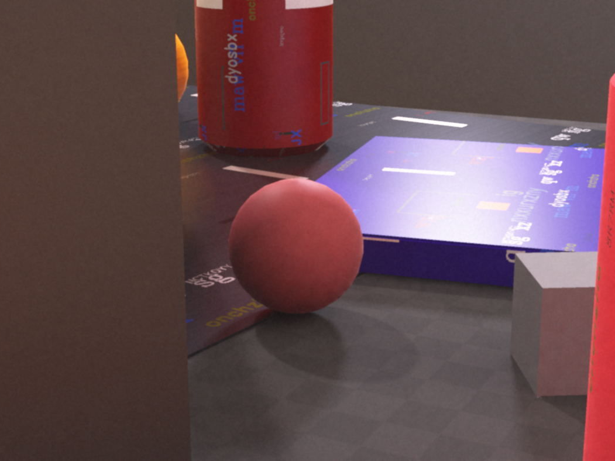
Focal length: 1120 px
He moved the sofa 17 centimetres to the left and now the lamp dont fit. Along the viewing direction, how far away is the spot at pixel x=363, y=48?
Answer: 304.8 centimetres
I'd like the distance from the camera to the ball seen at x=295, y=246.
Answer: 33.5 centimetres
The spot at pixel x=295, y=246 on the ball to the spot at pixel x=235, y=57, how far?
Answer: 25 centimetres
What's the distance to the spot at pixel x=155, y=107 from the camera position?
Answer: 17.6 centimetres
